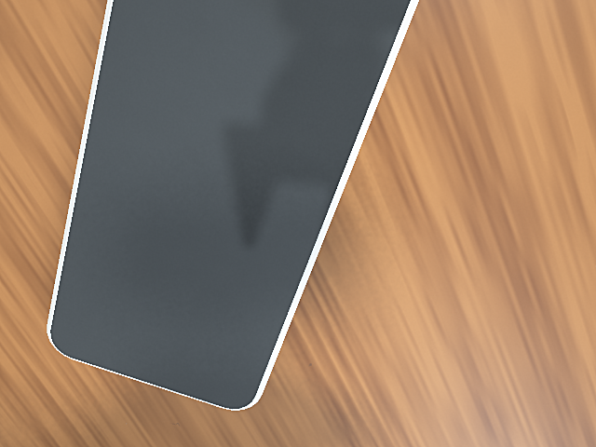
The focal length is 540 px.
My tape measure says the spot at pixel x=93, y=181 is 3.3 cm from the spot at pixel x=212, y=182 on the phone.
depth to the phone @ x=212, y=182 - 14.6 cm
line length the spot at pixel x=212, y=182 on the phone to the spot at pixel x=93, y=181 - 3.3 cm
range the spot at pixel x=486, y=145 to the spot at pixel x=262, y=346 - 8.6 cm
